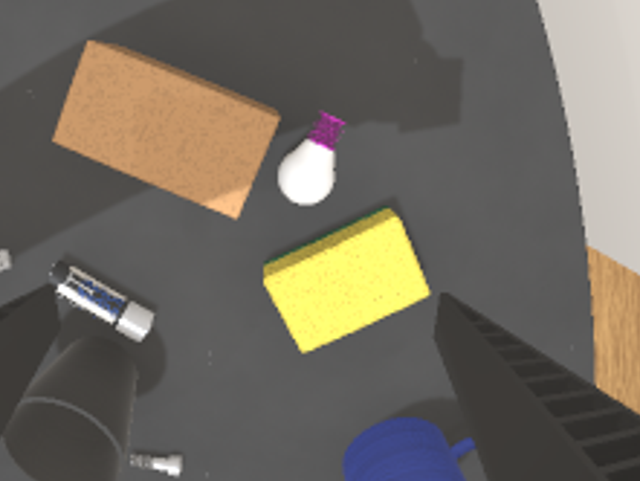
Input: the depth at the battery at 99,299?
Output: Around 11.5 in.
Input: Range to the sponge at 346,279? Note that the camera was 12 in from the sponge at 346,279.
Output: The depth is 12 in.
